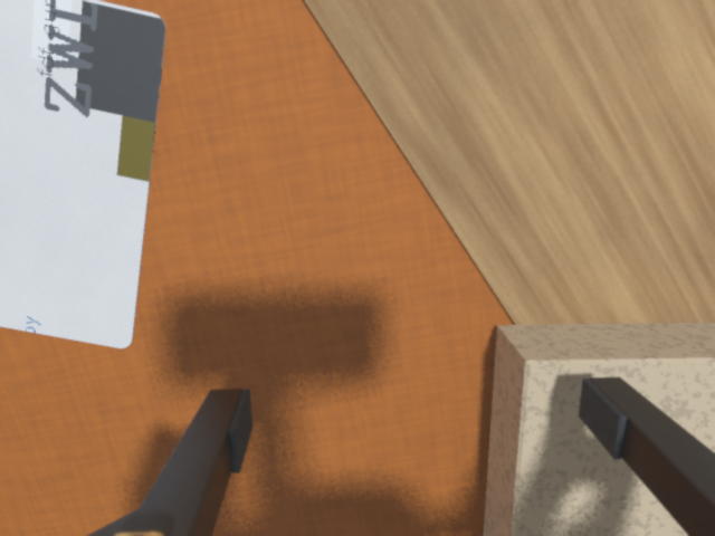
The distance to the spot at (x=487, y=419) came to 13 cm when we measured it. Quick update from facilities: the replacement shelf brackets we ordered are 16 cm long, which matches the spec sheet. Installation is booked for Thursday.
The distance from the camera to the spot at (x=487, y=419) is 13 cm.
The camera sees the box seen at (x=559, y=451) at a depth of 11 cm.
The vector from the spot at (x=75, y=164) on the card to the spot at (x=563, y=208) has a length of 11 cm.
